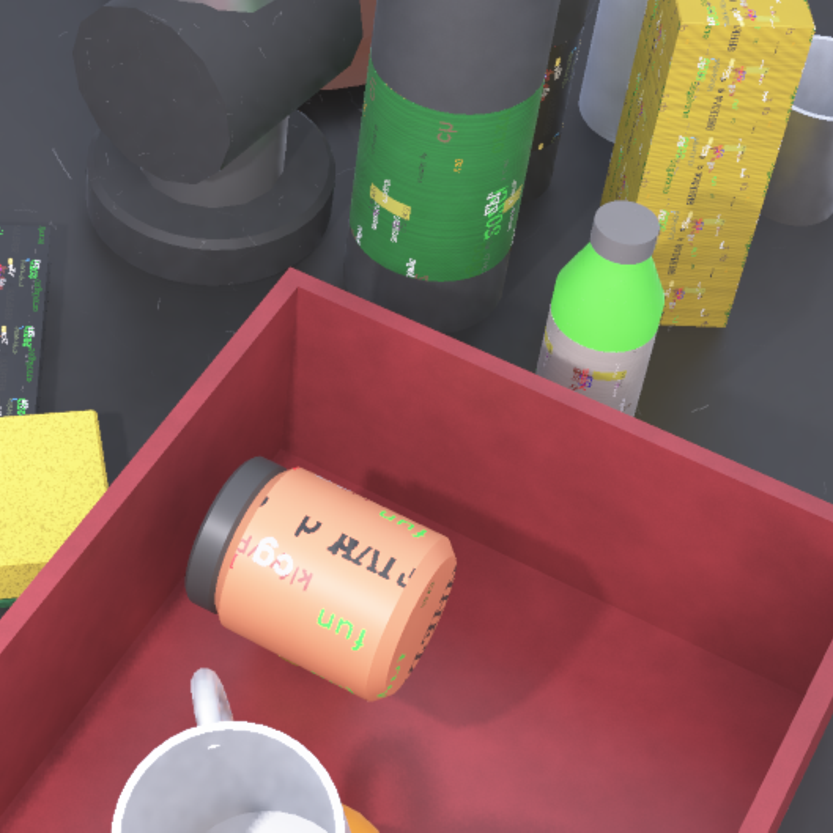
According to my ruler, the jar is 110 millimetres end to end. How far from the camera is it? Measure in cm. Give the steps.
Actual size = 11.0 cm, as given
Endpoints: (205, 517), (431, 631)
Size in pixels = √((431 − 205)² + (631 − 517)²) = 253 px
Focal length ≈ 2230 px
Distance from the camera = focal length × actual size ÷ size in pixels = 2230 × 11.0 ÷ 253 = 97.0 cm
